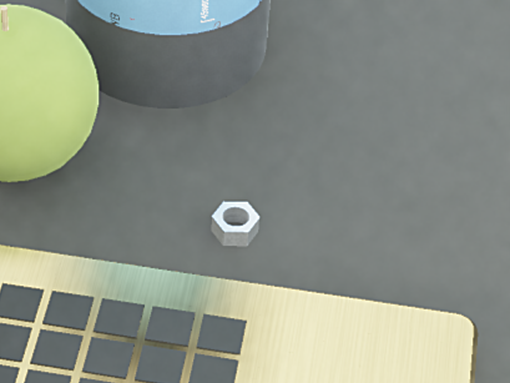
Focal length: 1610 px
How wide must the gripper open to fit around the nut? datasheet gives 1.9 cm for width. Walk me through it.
Real size ≈ 1.9 cm (your figure)
There's nothing to calculate: the width is 1.9 cm.
